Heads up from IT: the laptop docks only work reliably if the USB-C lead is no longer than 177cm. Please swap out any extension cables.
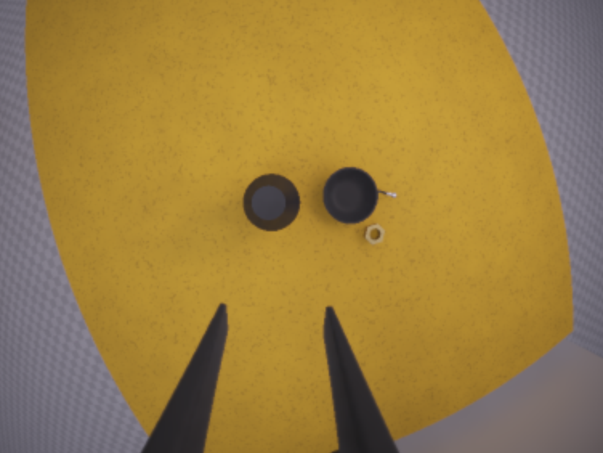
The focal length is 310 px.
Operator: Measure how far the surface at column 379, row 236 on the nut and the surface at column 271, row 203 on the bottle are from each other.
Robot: Roughly 21.1cm.
